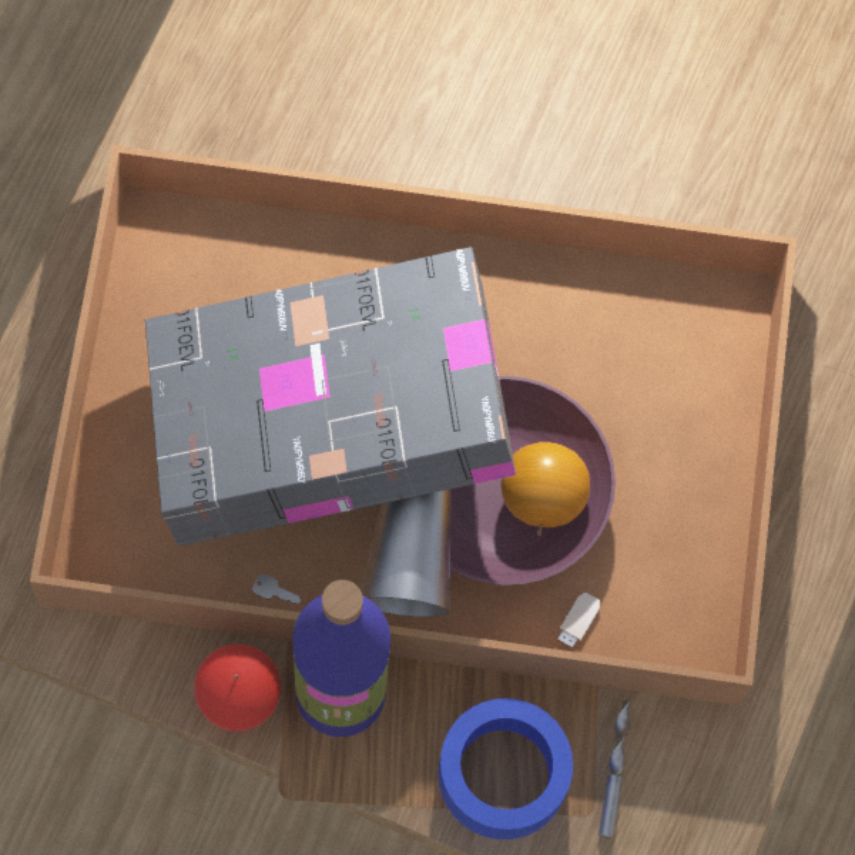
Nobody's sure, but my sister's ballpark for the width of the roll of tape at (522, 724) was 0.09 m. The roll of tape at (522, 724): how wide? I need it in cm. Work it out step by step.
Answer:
Distance ≈ 218.8 cm
Edges: (439, 768), (572, 768)
Apparent span = 572 − 439 = 133 px
Focal length ≈ 2670 px
True span = distance × apparent span / focal length = 218.8 × 133 / 2670 = 10.9 cm
